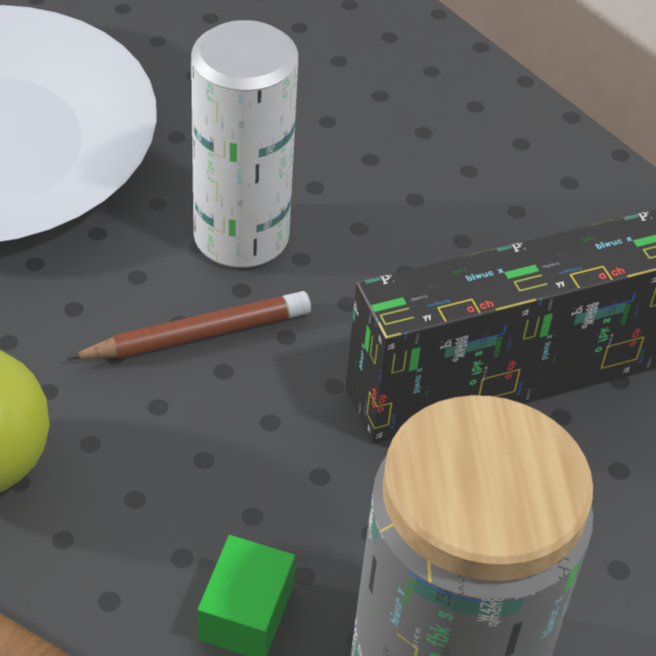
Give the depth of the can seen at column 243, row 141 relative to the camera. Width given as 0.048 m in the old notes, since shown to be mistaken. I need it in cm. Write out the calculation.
Real size ≈ 5.1 cm
Edges: (193, 143), (293, 143)
Apparent size = 293 - 193 = 100 px
Focal length ≈ 1550 px
Depth = focal length * real size / apparent size = 1550 * 5.1 / 100 = 79.0 cm
